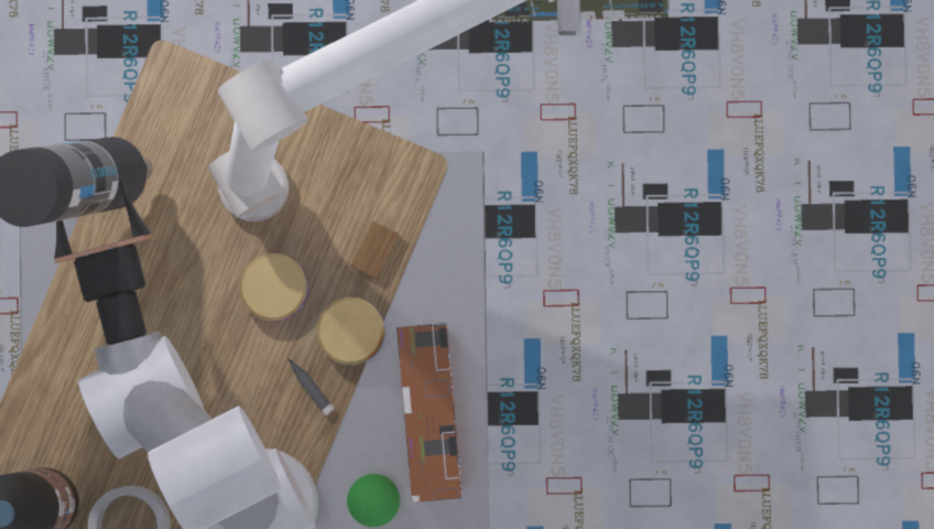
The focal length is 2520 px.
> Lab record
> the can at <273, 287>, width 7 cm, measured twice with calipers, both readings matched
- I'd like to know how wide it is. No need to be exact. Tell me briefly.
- Edge to edge, the can at <273, 287> spans 7 cm.
